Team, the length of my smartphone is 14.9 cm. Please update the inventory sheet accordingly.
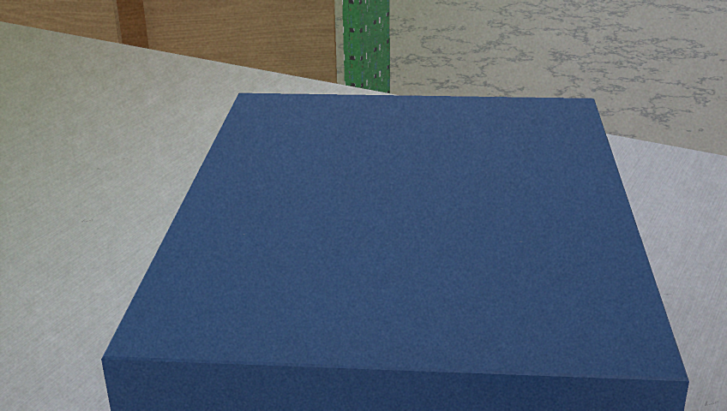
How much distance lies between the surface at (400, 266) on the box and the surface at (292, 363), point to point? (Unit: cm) roughly 7.3 cm
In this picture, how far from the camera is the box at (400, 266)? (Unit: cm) It's 38.4 cm away.
